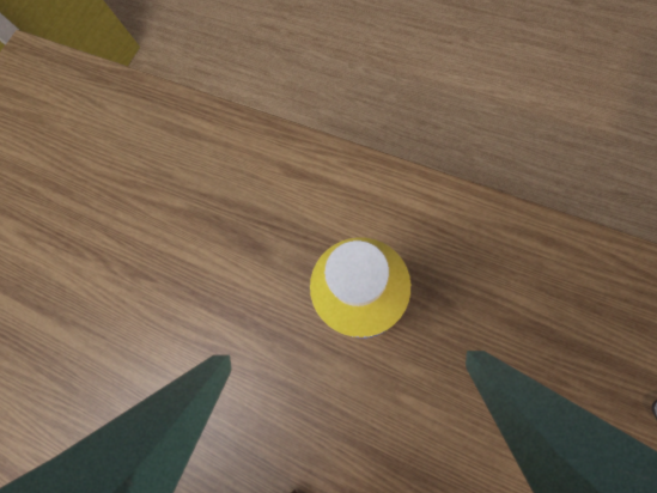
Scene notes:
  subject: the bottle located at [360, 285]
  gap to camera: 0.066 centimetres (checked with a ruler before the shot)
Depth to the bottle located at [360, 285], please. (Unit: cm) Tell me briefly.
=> It looks closer to 15.2 centimetres, so I'd double-check that 0.066 centimetres.
